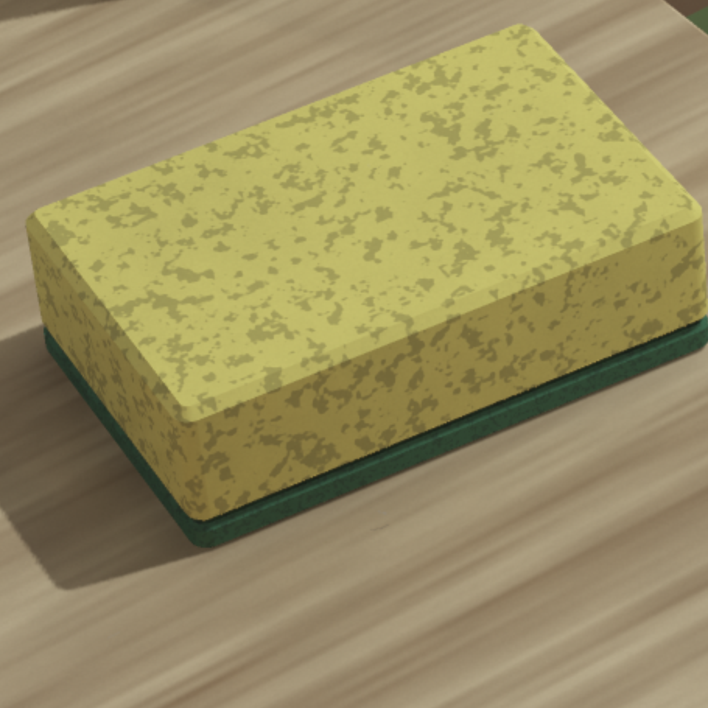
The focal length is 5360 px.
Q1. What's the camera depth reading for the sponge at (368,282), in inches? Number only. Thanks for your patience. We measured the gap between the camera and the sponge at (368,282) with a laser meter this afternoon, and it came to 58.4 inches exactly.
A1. 58.4

